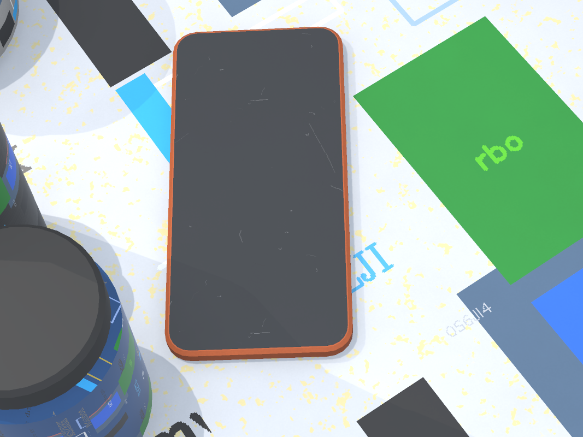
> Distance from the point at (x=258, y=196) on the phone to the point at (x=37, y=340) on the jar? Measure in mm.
It's about 154 millimetres.
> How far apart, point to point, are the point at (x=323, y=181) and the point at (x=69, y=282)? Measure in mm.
It comes to 154 millimetres.
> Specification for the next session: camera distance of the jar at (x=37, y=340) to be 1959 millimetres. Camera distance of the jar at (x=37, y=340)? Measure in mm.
Approximately 497 millimetres.
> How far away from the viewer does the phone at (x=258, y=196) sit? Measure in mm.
It's roughly 623 millimetres from the lens.
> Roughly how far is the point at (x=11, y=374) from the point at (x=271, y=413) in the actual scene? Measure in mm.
Estimated: 131 millimetres.
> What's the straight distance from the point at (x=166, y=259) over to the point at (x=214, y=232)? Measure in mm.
Roughly 23 millimetres.
